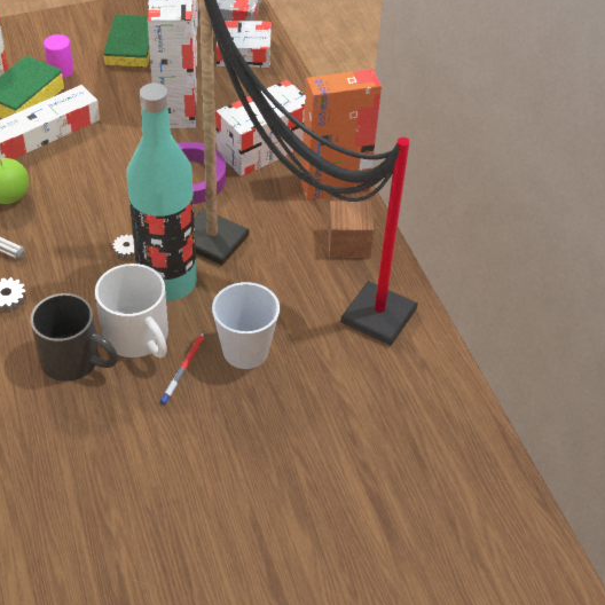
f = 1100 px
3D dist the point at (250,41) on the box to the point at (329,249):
42.9 centimeters
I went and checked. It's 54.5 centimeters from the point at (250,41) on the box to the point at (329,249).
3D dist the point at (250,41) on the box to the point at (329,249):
54.5 centimeters
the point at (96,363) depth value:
161.9 centimeters
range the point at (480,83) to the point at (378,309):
69.5 centimeters
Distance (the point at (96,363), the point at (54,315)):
10.1 centimeters
